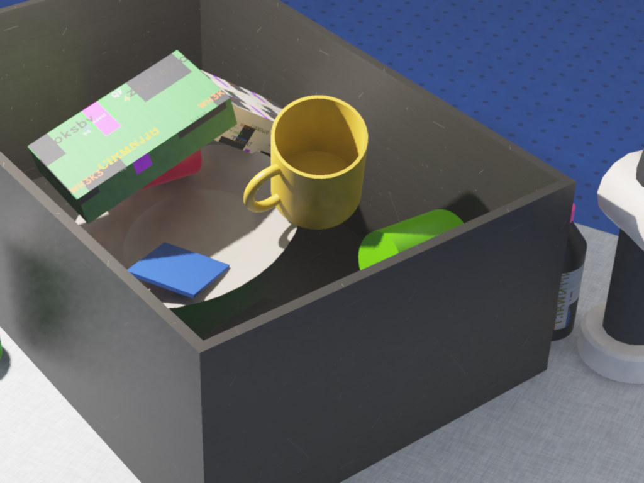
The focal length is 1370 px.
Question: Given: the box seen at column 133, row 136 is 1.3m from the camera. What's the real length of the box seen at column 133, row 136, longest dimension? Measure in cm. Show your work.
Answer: Distance from the camera ≈ 130.0 cm (as stated)
Endpoints: (54, 187), (212, 82)
Span in the image = √((212 - 54)² + (187 - 82)²) = 190 px
Physical span = distance from the camera · span in the image / focal length = 130.0 · 190 / 1370 = 18.0 cm
